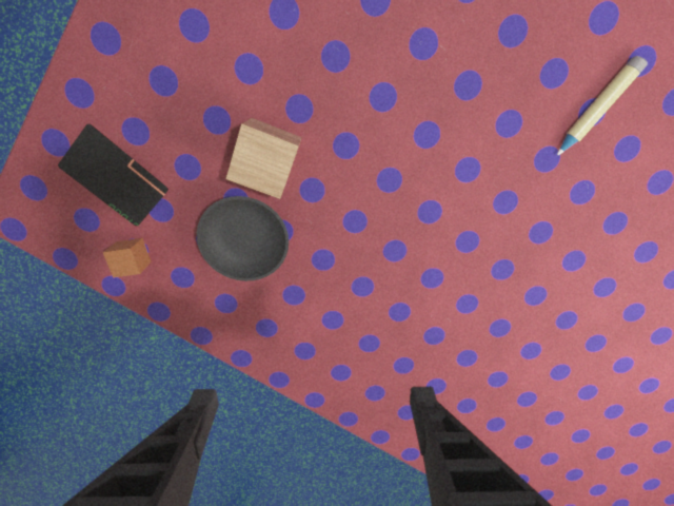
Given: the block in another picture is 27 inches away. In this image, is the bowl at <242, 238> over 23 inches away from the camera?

Nope.

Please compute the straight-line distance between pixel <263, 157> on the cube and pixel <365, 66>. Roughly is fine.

Roughly 5 inches in a straight line.

